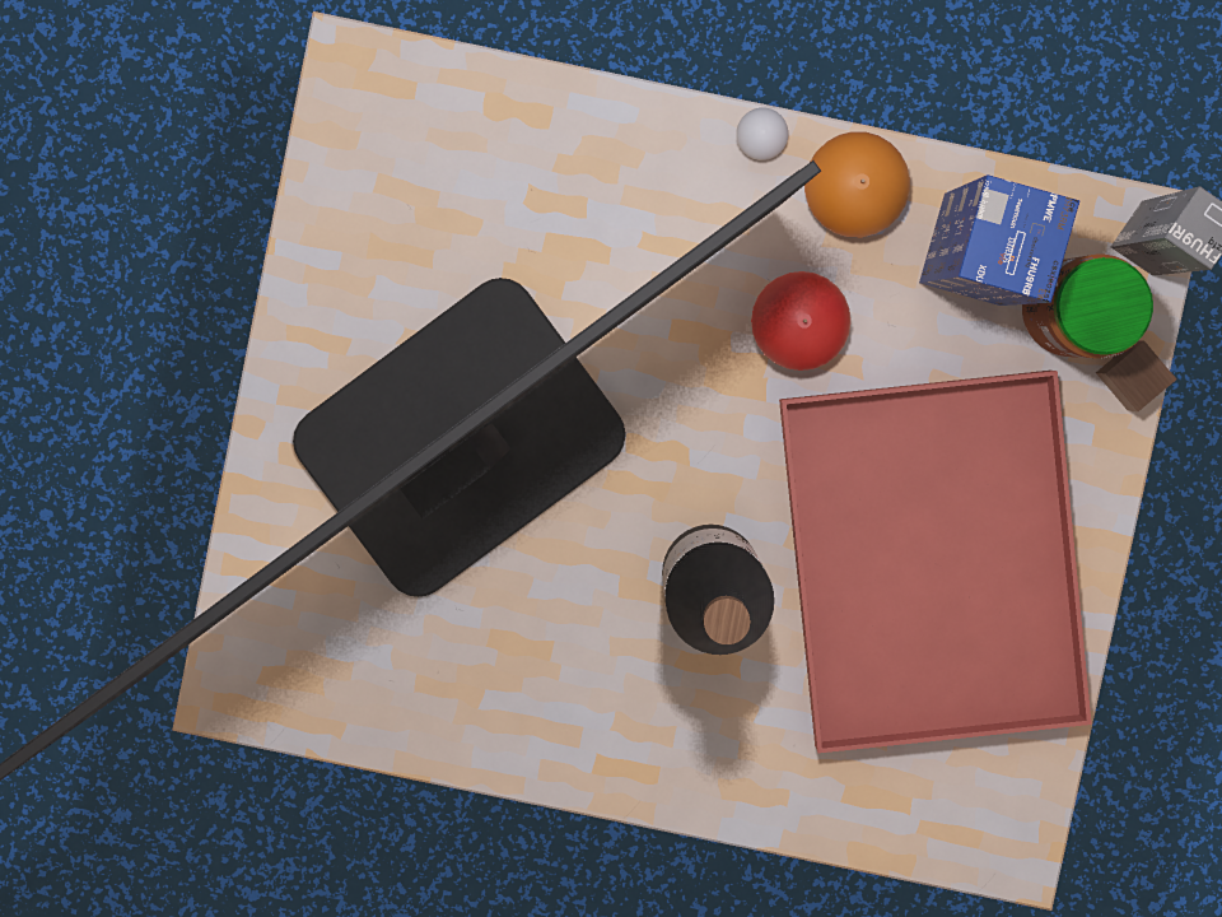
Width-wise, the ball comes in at 4 cm.
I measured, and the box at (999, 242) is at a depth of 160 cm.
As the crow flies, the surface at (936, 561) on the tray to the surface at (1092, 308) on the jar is 26 cm.
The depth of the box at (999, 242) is 160 cm.
